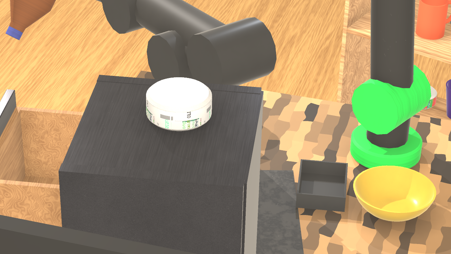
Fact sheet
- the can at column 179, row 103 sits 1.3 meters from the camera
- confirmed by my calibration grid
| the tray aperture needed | 0.07 meters |
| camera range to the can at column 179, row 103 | 1.3 meters |
